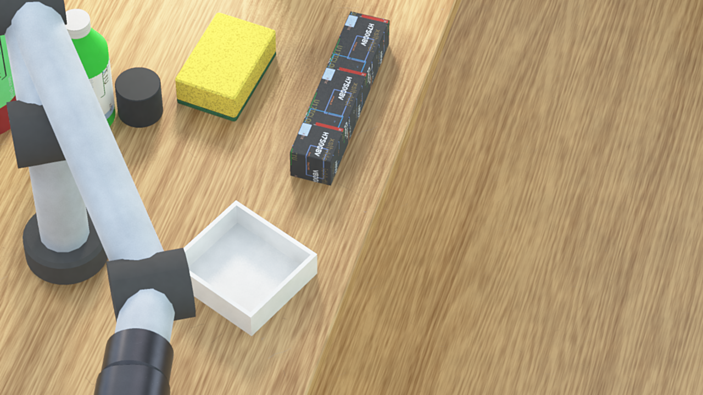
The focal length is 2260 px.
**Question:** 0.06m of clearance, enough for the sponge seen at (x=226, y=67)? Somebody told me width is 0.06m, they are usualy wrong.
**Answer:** No.

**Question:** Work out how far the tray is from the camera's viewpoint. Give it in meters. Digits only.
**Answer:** 2.3

